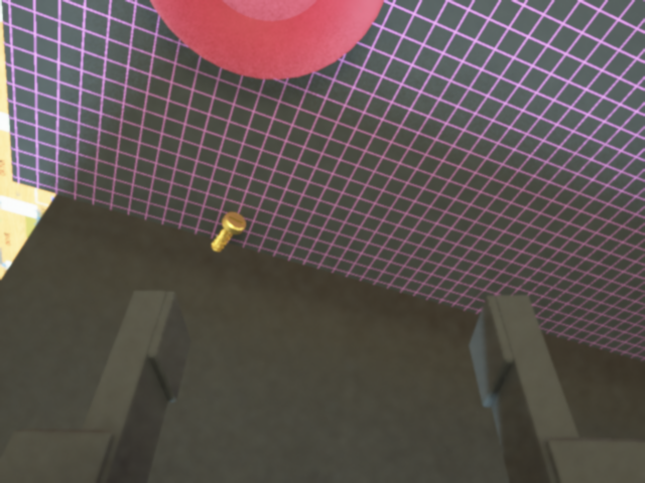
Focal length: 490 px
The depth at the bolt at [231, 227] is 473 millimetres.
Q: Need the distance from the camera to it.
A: 473 millimetres
